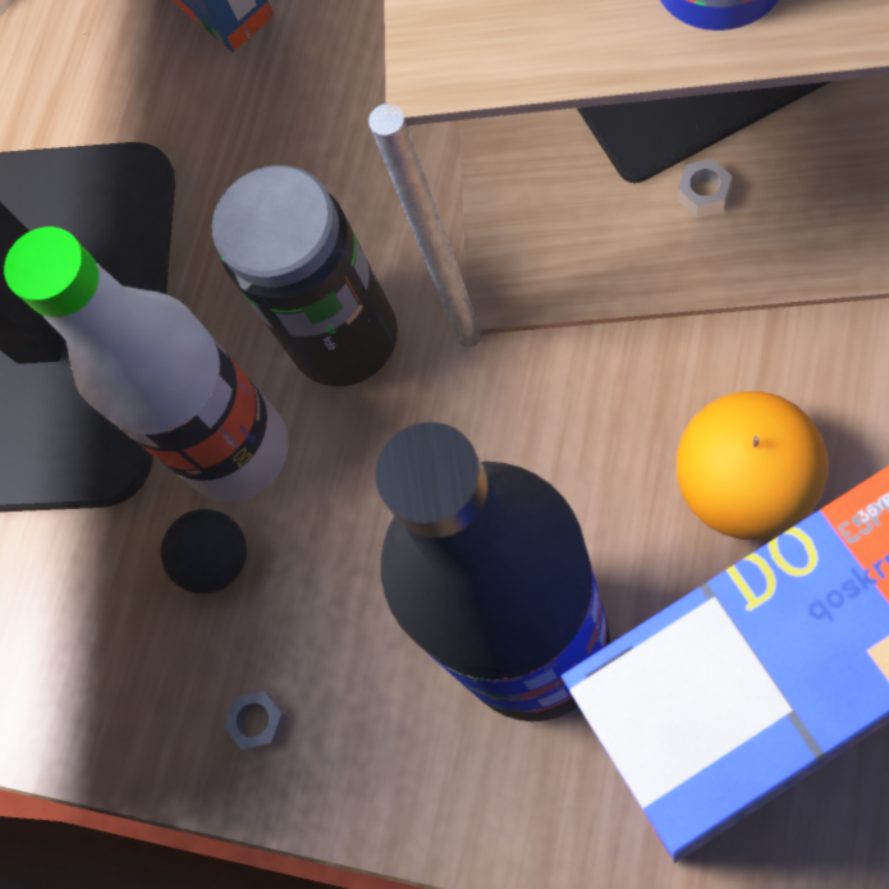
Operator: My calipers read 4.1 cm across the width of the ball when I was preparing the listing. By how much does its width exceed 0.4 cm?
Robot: That comes to 3.7 cm.
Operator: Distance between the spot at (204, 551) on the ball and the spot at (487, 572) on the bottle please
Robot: I get 25.7 cm.
